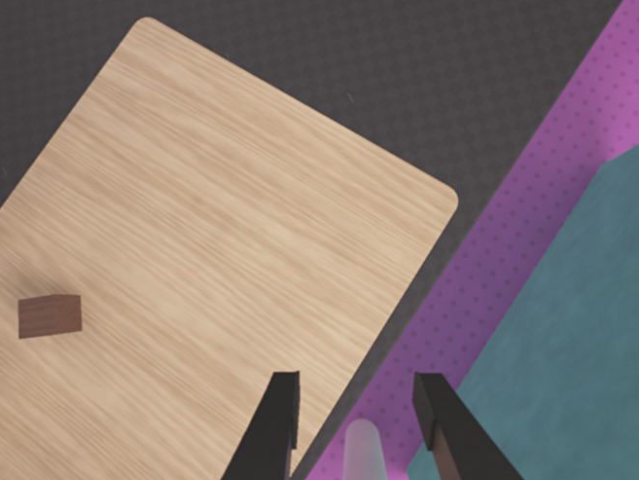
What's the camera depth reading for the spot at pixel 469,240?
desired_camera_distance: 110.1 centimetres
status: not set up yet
111.9 centimetres

